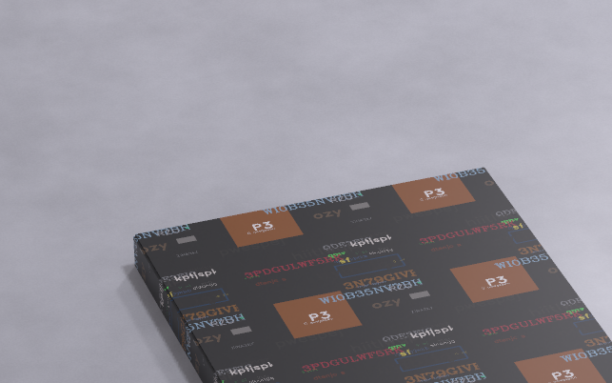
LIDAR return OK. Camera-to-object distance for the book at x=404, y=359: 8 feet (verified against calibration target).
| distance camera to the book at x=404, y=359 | 8 feet |
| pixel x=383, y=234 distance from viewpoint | 8 feet |
